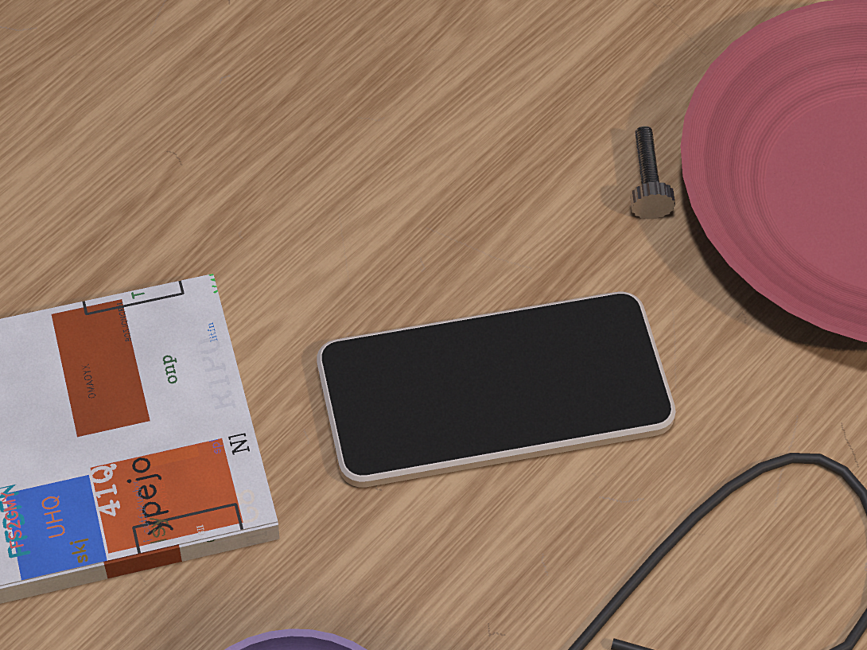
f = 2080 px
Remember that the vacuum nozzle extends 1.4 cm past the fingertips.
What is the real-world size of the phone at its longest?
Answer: ~14.1 cm.
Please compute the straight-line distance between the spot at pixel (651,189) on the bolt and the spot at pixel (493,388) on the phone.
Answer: ~11.7 cm.
